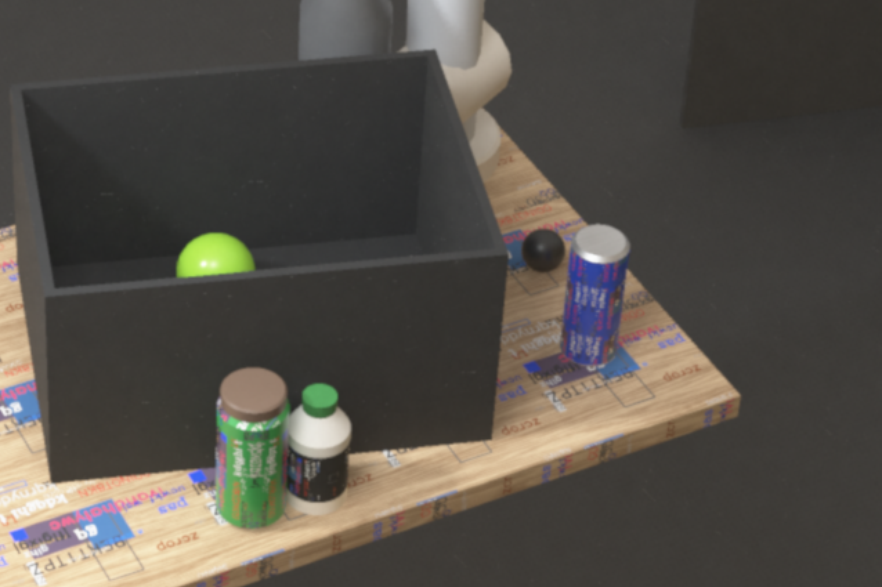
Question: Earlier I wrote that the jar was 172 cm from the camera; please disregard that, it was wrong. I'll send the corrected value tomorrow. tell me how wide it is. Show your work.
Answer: Distance ≈ 255.2 cm
Edges: (218, 447), (287, 448)
Size in the image = √((287 - 218)² + (448 - 447)²) = 69 px
Focal length ≈ 2990 px
Physical size = distance × size in the image / focal length = 255.2 × 69 / 2990 = 5.9 cm
